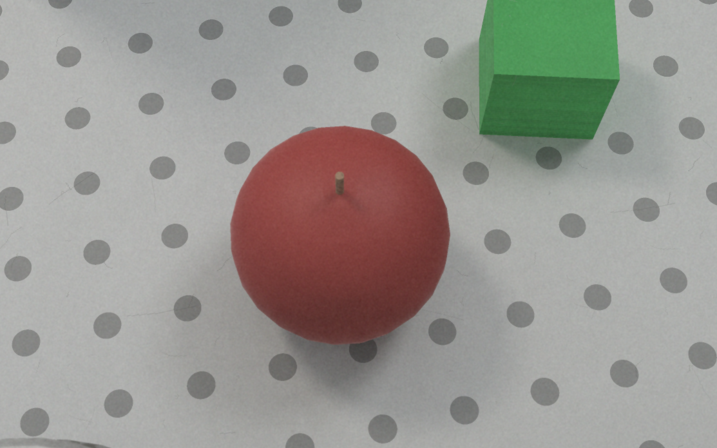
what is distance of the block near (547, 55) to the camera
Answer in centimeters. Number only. 35.4
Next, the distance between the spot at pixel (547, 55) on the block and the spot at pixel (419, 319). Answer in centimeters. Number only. 9.9
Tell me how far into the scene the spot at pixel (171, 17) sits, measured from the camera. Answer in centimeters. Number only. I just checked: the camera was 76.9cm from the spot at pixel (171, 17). 76.9
